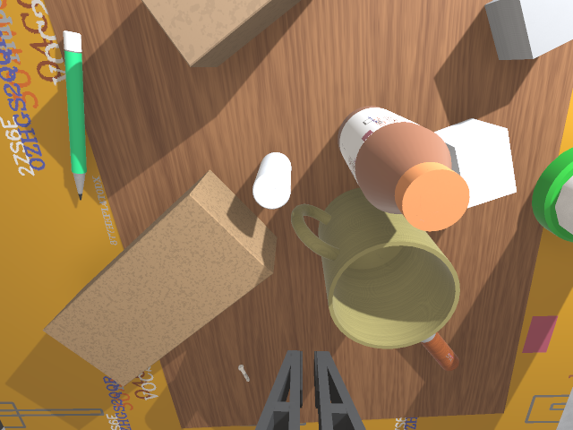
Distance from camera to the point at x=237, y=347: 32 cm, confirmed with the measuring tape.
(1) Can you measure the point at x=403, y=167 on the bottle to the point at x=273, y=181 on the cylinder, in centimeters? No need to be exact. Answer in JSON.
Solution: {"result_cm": 8}
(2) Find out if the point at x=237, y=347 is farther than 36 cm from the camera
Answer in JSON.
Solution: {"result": false}
